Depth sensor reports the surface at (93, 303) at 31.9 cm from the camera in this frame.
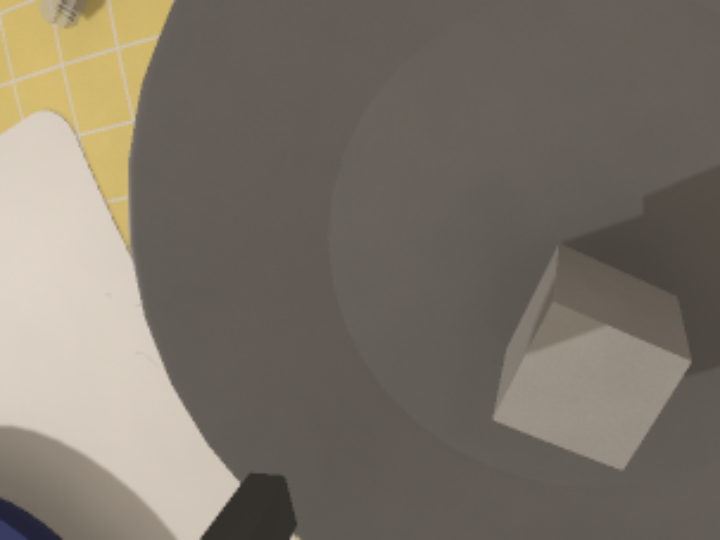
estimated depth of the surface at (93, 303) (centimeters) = 31.9
